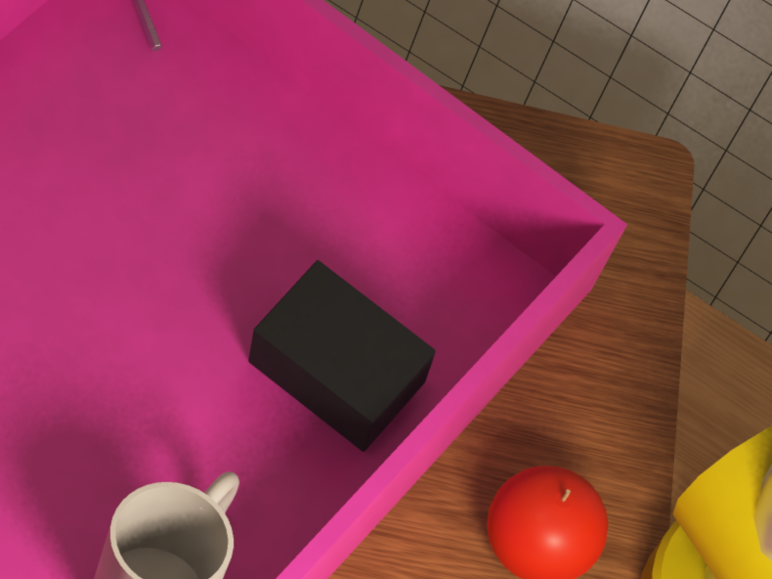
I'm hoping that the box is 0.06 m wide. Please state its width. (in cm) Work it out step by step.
Distance ≈ 154.9 cm
Edges: (276, 304), (405, 405)
Apparent size = √((405 - 276)² + (405 - 304)²) = 164 px
Focal length ≈ 2620 px
Actual size = distance × apparent size / focal length = 154.9 × 164 / 2620 = 9.7 cm
